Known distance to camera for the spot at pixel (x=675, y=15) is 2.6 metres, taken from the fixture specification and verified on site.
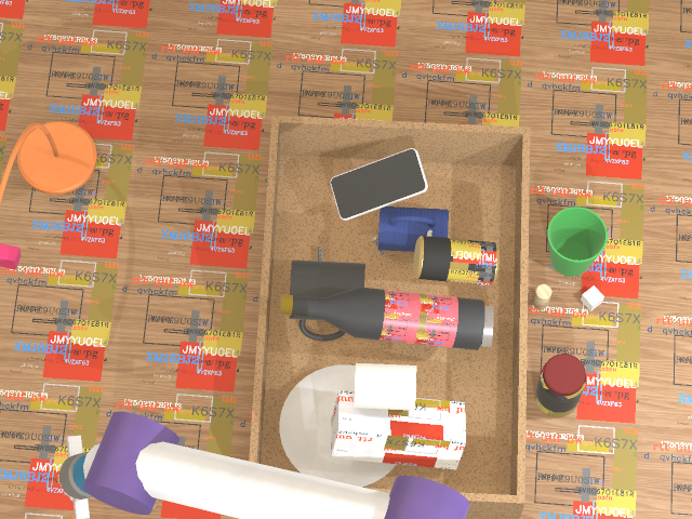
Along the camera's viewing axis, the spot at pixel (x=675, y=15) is 2.6 metres out.
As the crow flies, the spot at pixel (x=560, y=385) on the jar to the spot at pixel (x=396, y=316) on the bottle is 0.2 metres.
